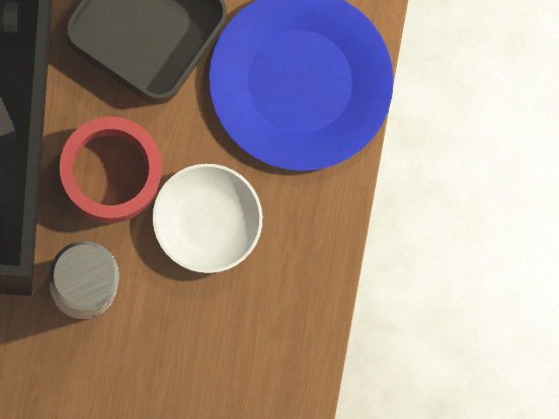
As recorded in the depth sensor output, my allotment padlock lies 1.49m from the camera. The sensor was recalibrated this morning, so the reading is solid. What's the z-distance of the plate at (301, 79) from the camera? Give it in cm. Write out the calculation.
Physical size ≈ 18.3 cm
Opposite edges: (236, 15), (366, 144)
Size in pixels = √((366 - 236)² + (144 - 15)²) = 183 px
Focal length ≈ 2570 px
Distance = focal length × physical size / size in pixels = 2570 × 18.3 / 183 = 257.0 cm
